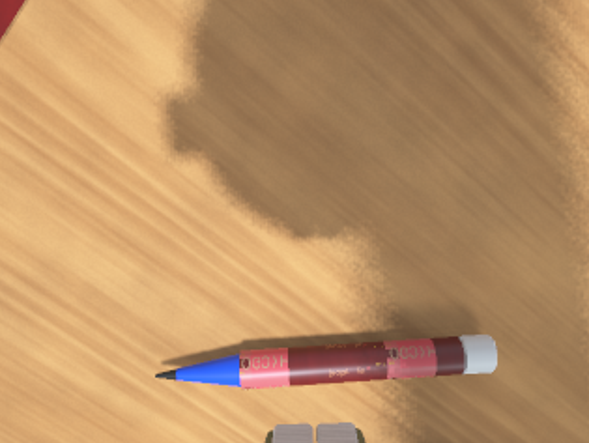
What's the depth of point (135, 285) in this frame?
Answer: approx. 192 millimeters
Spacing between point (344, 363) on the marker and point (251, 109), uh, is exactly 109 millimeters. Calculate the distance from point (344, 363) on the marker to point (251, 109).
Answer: 109 millimeters
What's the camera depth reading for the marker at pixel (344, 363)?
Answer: approx. 197 millimeters
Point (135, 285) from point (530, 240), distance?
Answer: approx. 169 millimeters
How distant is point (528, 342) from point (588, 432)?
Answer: approx. 59 millimeters
